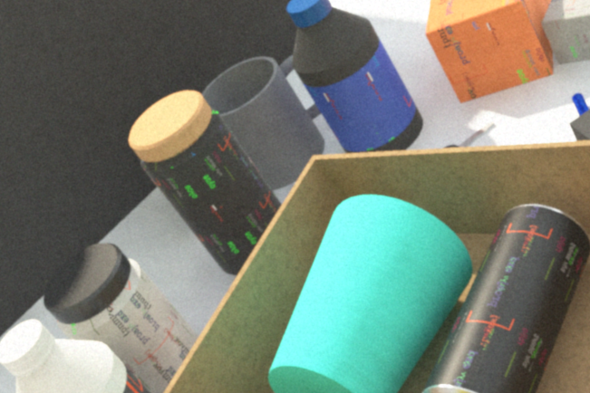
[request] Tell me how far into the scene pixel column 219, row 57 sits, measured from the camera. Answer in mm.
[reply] roughly 927 mm
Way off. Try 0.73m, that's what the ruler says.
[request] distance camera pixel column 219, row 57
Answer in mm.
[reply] 730 mm
